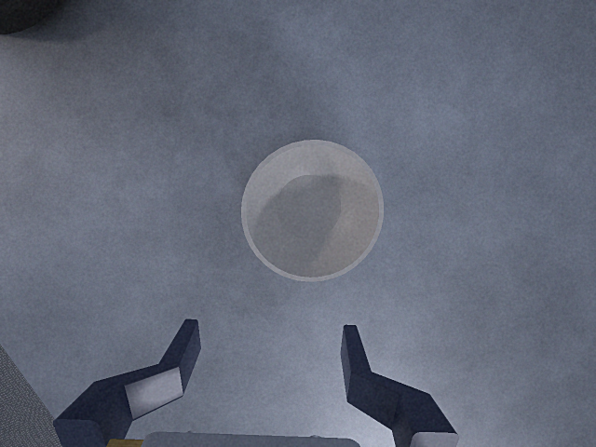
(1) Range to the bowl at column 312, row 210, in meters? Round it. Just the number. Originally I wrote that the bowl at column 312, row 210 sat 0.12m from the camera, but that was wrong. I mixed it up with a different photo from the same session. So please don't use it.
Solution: 0.22
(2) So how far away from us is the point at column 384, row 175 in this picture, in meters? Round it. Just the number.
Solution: 0.23
